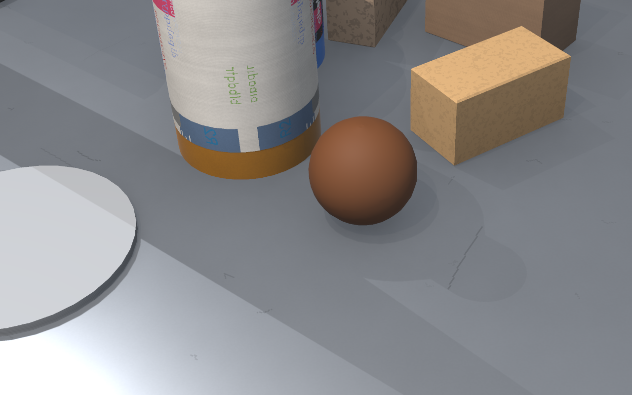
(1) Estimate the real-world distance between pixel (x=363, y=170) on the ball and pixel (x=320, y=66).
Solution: approx 13.9 centimetres
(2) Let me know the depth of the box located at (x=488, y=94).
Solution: The box located at (x=488, y=94) sits about 41.6 centimetres away.
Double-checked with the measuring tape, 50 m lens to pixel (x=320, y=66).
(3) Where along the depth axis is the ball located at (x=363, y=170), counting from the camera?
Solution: Looks like 37.4 centimetres.
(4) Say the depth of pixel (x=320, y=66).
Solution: About 50 centimetres, going by the photo. Is 50 m a typo?
